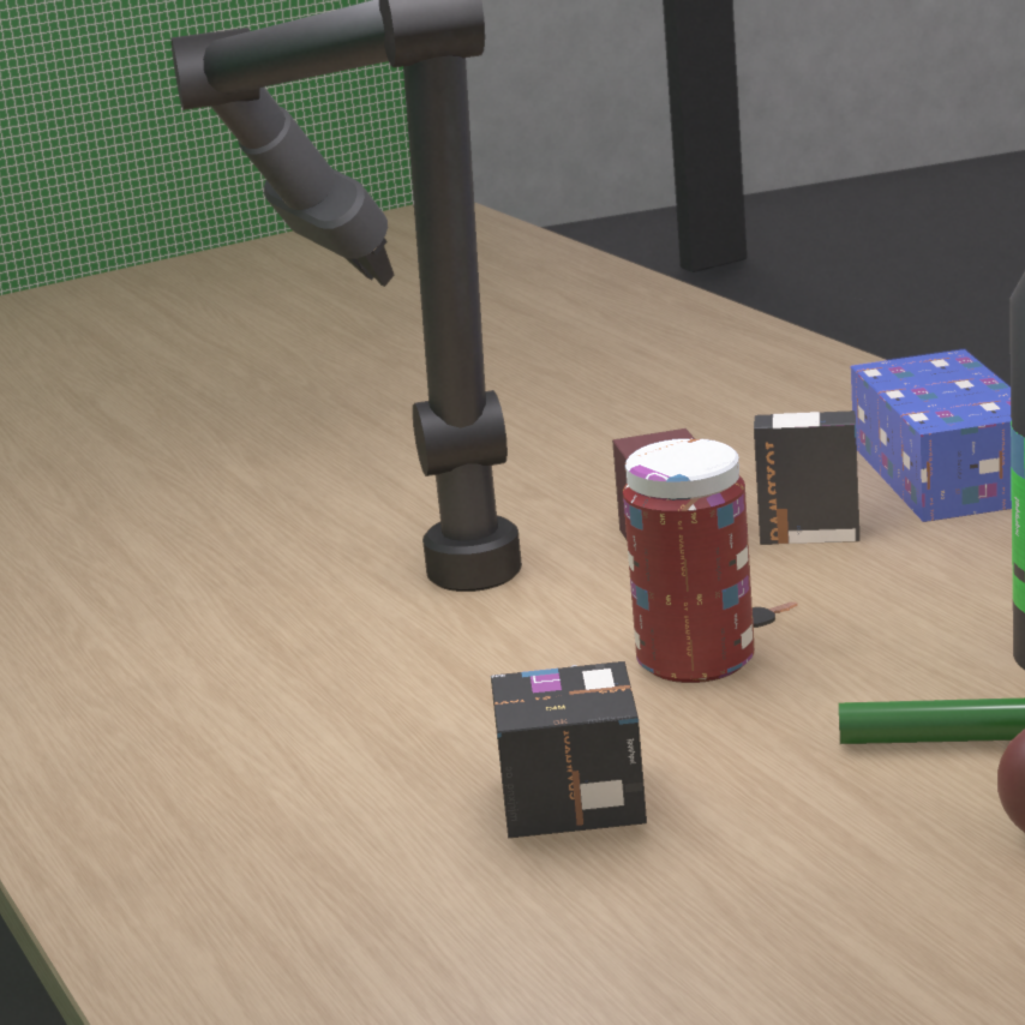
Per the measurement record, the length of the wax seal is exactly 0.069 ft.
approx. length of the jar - 0.5 ft
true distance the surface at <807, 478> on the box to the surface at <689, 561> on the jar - 0.8 ft
